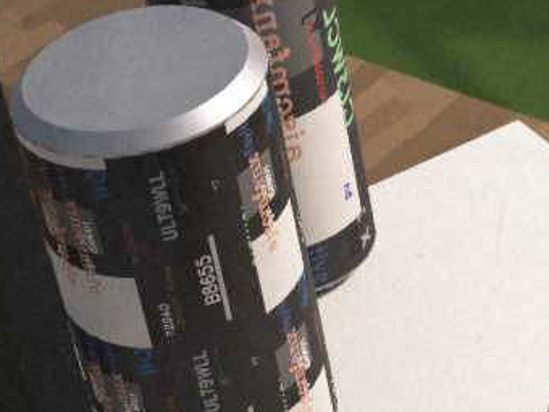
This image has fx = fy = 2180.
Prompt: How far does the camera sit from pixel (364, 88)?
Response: 0.745m.

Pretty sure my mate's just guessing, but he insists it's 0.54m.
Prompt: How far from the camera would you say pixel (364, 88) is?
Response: 0.745m.

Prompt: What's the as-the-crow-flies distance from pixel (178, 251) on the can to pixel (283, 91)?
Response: 0.091m.

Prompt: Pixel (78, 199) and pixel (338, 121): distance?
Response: 0.12m.

